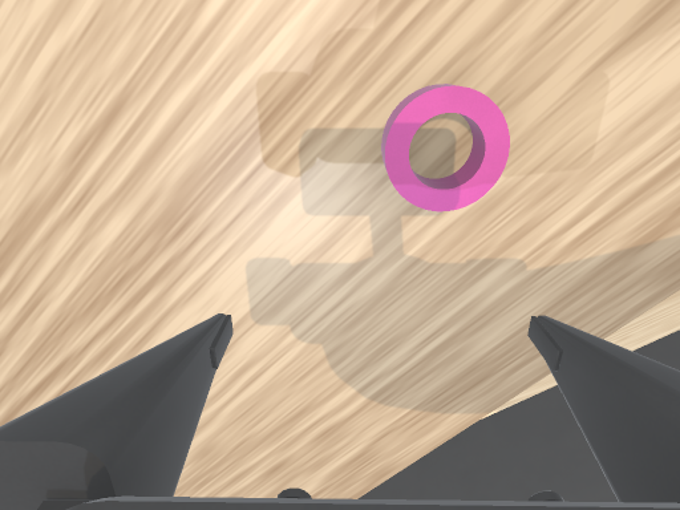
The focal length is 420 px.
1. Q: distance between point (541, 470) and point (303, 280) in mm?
approx. 526mm
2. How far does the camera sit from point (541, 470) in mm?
approx. 564mm
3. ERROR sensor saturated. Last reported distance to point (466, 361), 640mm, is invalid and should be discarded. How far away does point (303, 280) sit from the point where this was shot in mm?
approx. 224mm
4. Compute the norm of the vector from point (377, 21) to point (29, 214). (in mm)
approx. 191mm
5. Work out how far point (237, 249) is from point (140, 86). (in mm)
approx. 85mm
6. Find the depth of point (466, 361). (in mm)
approx. 245mm
